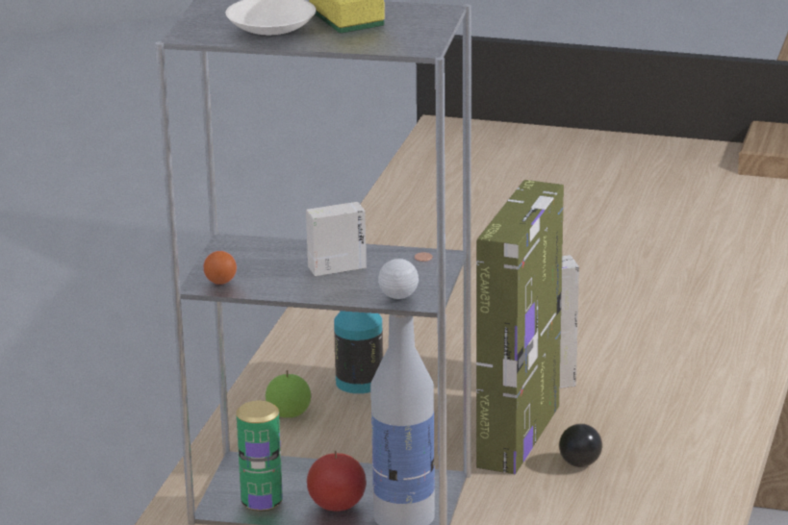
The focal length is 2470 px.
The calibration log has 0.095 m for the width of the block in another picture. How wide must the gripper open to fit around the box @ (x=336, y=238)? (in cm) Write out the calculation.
Depth ≈ 295.9 cm
Opposite edges: (307, 240), (364, 237)
Apparent size = √((364 - 307)² + (240 - 237)²) = 57 px
Actual size = depth × apparent size / focal length = 295.9 × 57 / 2470 = 6.8 cm
